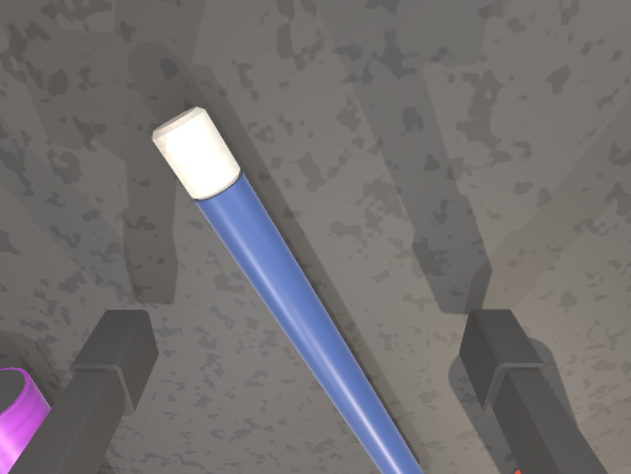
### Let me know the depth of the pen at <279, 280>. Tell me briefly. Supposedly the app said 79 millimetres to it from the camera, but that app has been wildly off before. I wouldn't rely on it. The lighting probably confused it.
It's roughly 85 millimetres from the lens.

